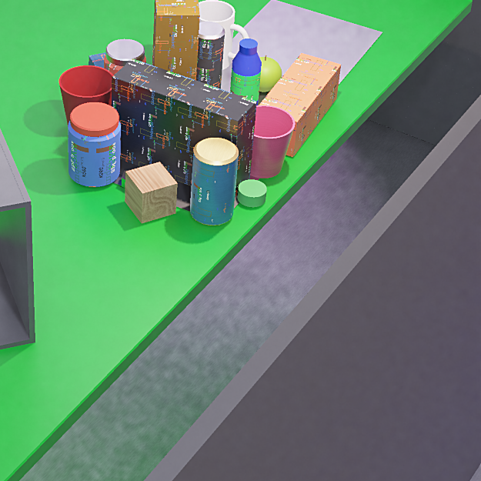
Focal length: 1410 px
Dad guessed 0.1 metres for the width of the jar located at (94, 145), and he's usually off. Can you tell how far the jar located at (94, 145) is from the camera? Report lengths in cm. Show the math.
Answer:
Actual size ≈ 7.9 cm
Edge pixels: (68, 145), (120, 145)
Size in the image = 120 - 68 = 52 px
Distance = focal length * actual size / size in the image = 1410 * 7.9 / 52 = 214.2 cm
